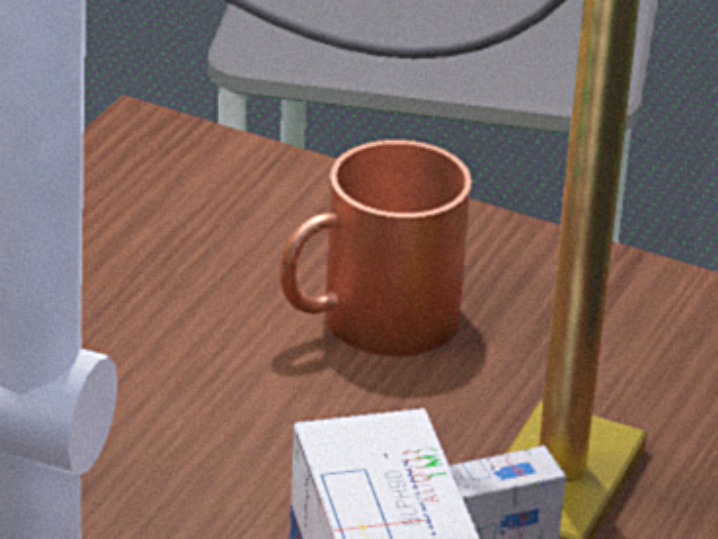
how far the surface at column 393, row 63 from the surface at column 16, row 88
1.65 metres.
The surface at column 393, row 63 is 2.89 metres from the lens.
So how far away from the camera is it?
2.89 metres.
